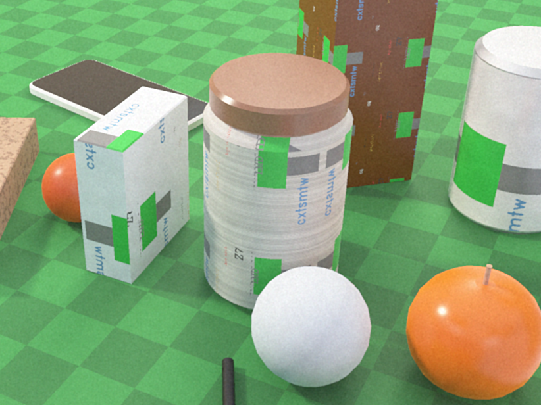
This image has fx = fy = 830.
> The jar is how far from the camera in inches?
15.4
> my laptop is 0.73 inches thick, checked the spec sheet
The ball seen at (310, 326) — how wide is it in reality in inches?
2.1
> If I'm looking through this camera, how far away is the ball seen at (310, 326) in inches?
14.4
